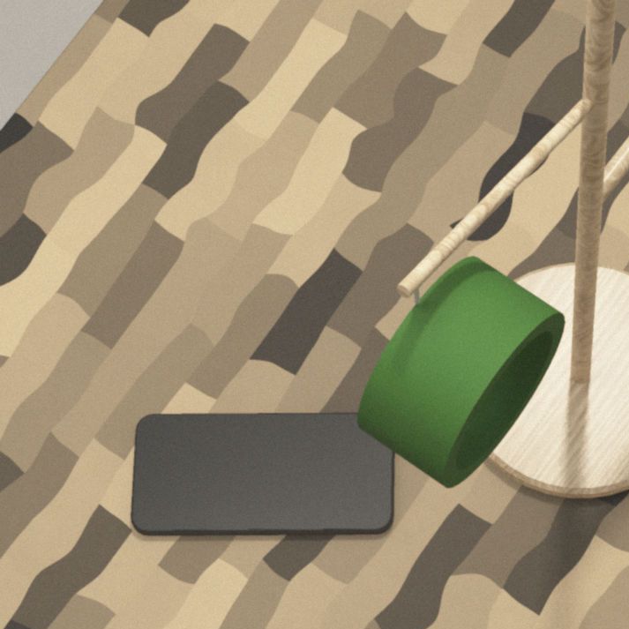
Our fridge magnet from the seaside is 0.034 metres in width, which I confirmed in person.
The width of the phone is 0.08 metres.
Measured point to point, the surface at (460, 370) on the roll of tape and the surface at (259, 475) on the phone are 0.42 metres apart.
